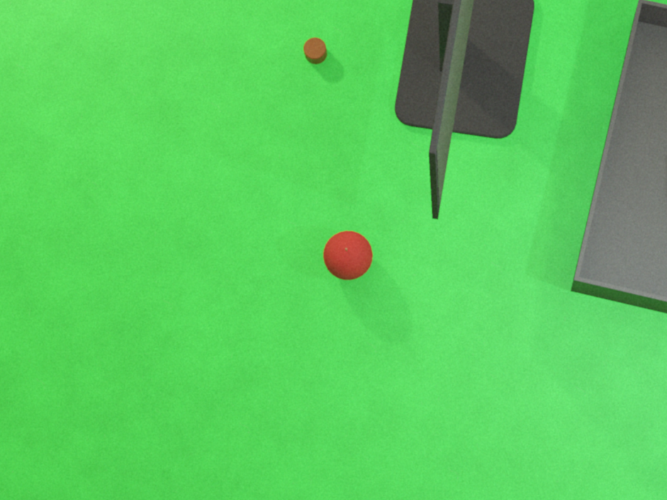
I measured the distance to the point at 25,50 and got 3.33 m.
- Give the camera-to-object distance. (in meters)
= 3.33
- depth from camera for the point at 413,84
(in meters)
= 3.25
